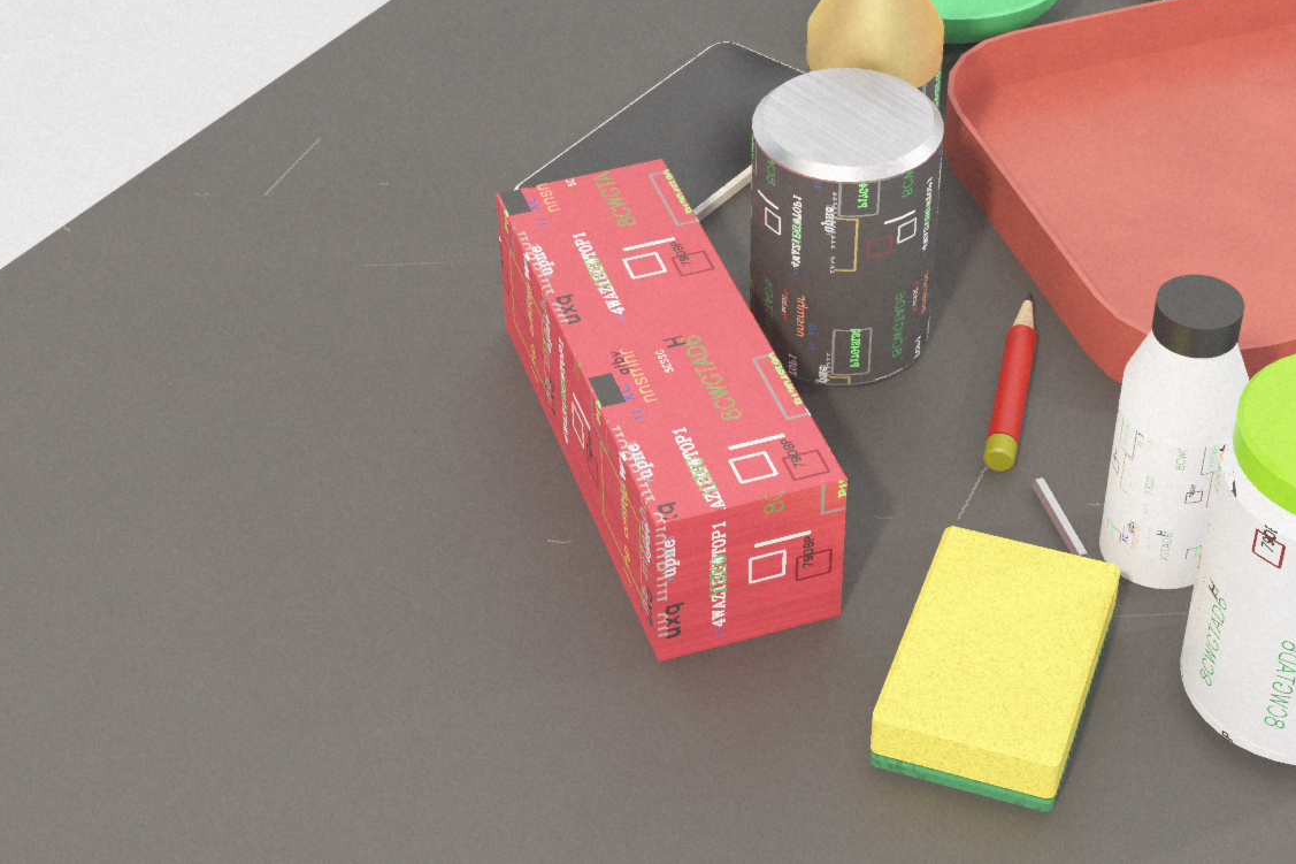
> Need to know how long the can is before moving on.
0.126 m
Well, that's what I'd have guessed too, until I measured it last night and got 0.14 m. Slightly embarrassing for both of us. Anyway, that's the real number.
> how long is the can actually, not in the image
0.14 m
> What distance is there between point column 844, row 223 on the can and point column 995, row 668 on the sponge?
0.21 m
